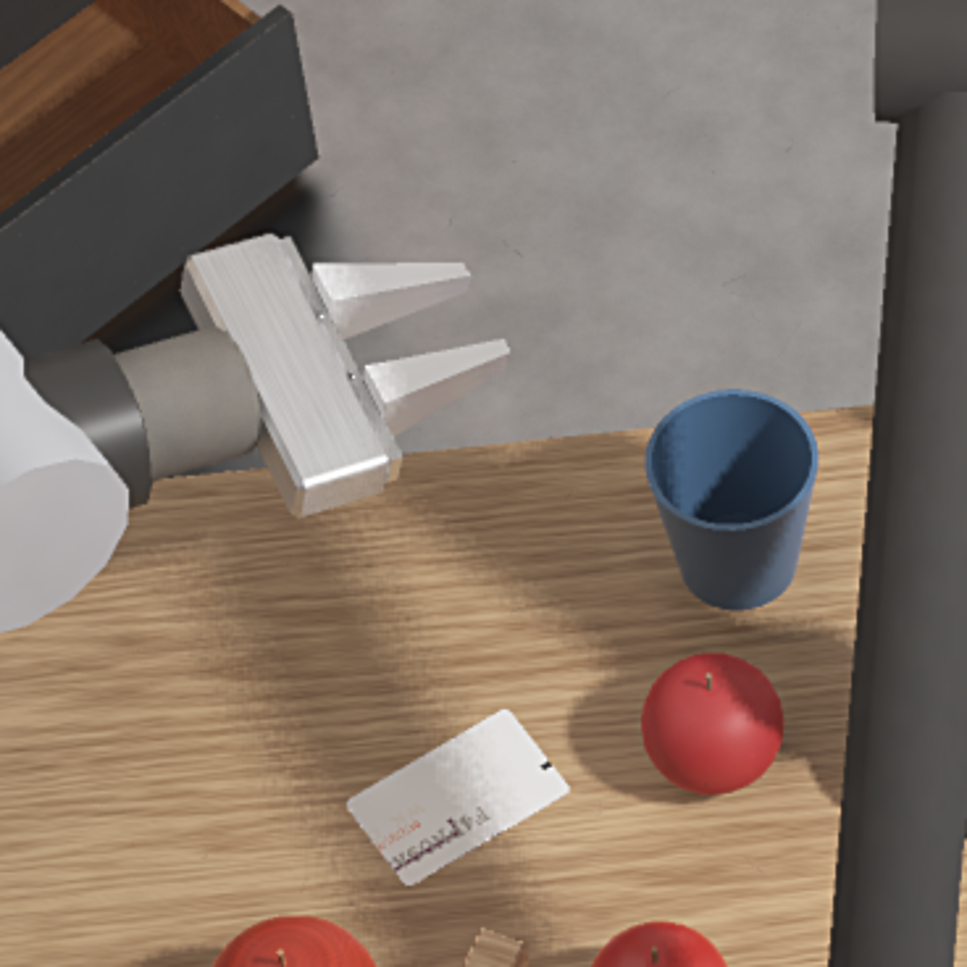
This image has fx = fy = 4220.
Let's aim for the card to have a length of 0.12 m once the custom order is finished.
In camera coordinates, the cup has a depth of 1.95 m.
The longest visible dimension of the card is 0.08 m.
